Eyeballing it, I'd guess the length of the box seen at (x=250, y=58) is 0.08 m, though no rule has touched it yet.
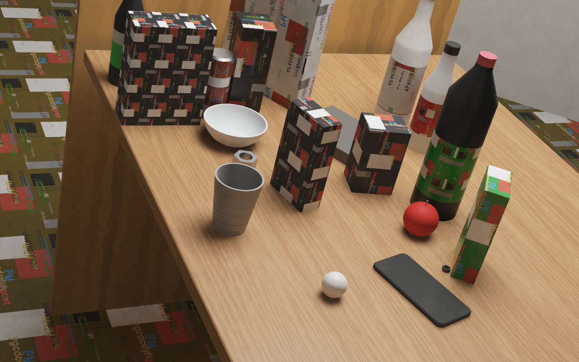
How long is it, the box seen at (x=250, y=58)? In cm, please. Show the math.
Depth ≈ 171.3 cm
Endpoints: (240, 105), (258, 13)
Size in the image = √((258 - 240)² + (105 - 13)²) = 94 px
Focal length ≈ 890 px
Actual size = depth · size in the image / focal length = 171.3 · 94 / 890 = 18.1 cm
